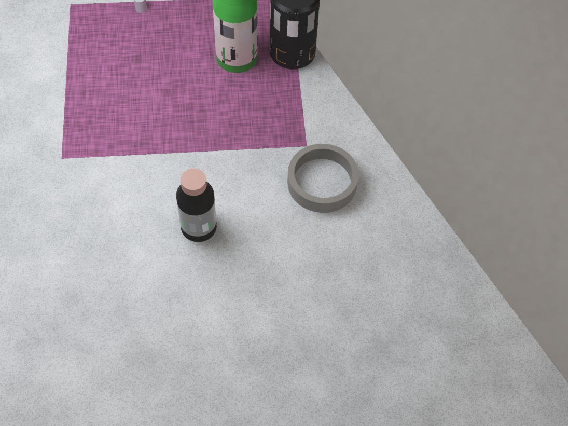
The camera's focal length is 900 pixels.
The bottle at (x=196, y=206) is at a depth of 1066 mm.
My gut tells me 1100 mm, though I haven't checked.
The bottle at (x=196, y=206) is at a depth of 1066 mm.
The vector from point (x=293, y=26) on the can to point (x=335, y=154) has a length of 181 mm.
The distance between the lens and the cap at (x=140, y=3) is 1311 mm.
